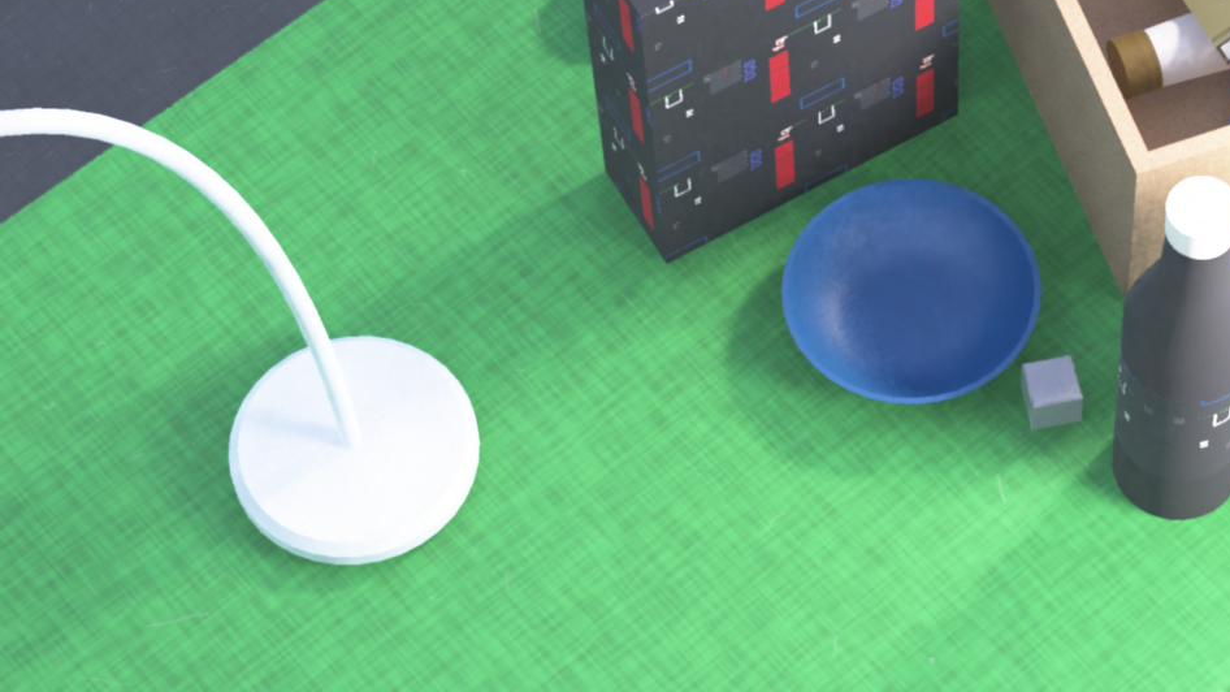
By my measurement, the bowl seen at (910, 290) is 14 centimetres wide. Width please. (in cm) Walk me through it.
Physical size ≈ 14.0 cm (given)
Answer: 14.0 cm
